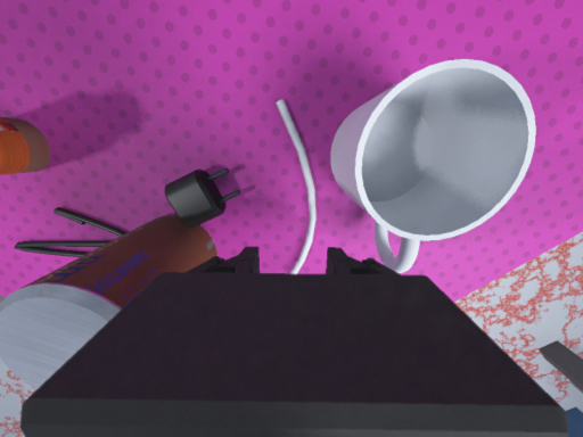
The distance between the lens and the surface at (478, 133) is 13 cm.
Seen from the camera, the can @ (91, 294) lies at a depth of 10 cm.
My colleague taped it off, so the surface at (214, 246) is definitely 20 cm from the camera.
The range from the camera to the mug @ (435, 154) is 17 cm.
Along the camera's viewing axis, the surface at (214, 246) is 20 cm out.
